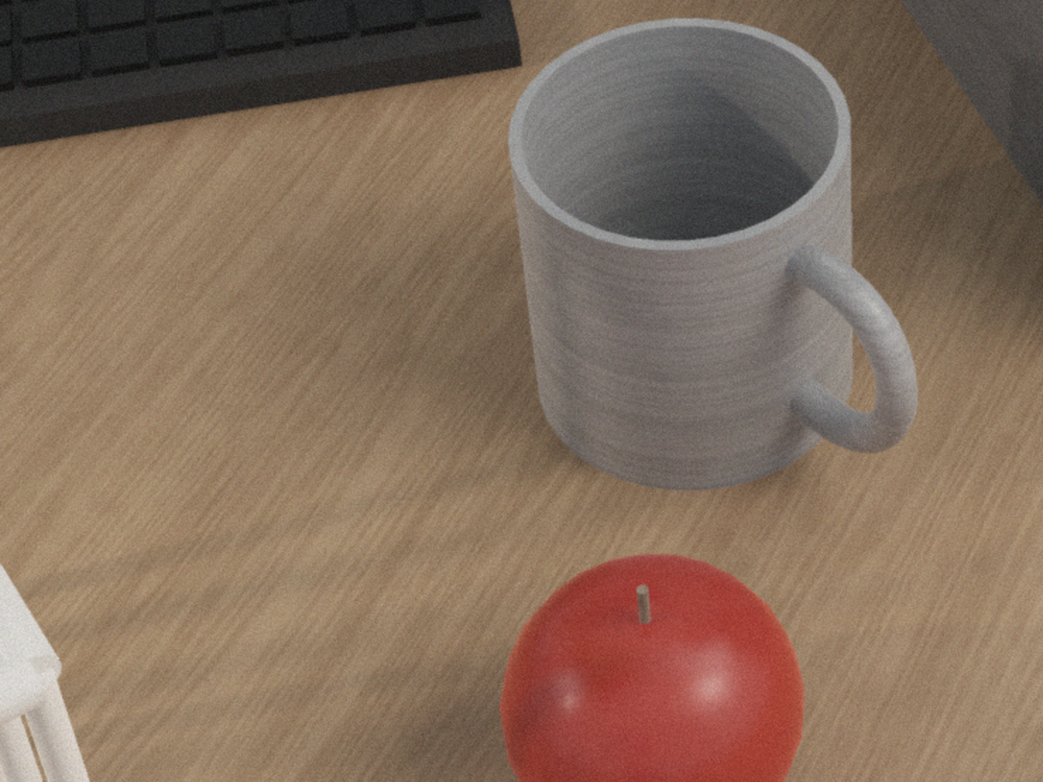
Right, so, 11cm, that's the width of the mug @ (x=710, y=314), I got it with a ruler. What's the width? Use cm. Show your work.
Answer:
Real size ~ 11.0 cm (from the question)
No estimate is needed, so the answer is 11.0 cm.
